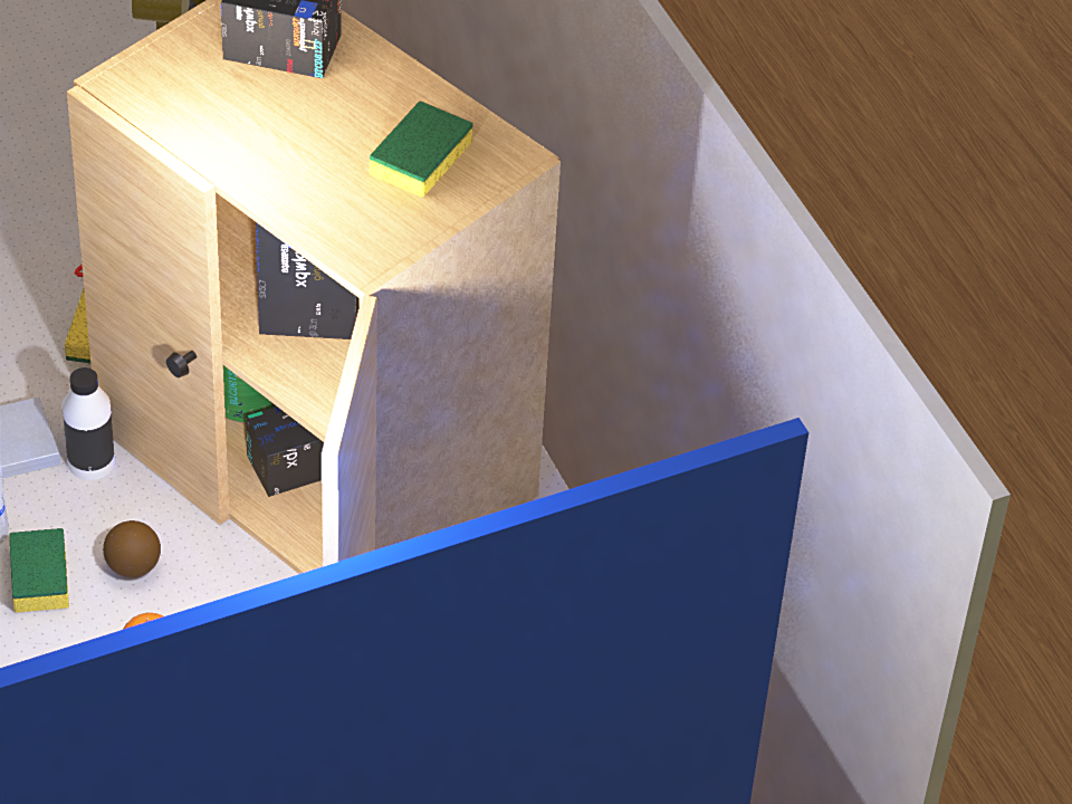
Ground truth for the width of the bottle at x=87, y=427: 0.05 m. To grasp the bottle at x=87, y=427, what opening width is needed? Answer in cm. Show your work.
True size = 5.0 cm, as given
There's nothing to calculate: the width is 5.0 cm.
